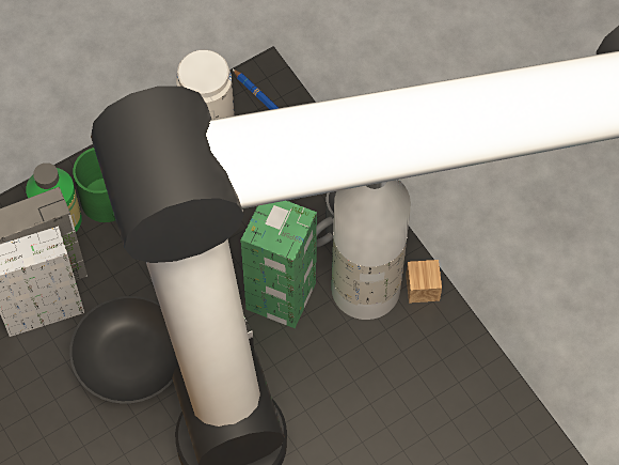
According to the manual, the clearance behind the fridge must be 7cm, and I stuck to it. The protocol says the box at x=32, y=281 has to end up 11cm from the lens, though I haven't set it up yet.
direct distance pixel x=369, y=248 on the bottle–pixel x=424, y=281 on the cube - 18cm
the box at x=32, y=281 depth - 198cm
